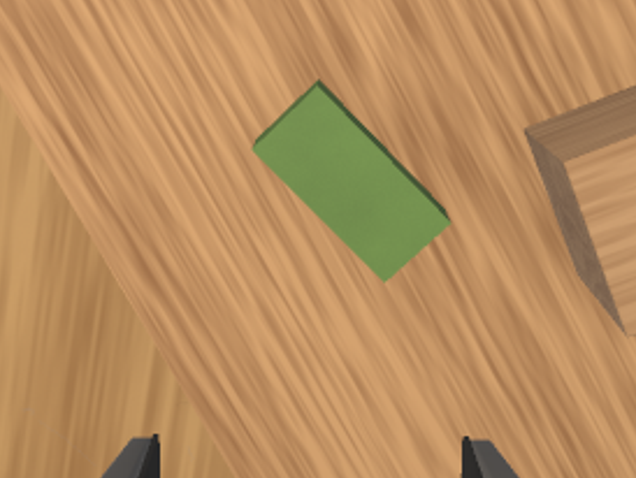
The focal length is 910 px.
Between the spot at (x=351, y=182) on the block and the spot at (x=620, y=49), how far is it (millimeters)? 101 millimeters
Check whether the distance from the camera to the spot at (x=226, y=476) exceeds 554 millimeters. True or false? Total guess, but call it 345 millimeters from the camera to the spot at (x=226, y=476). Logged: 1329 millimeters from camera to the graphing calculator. false
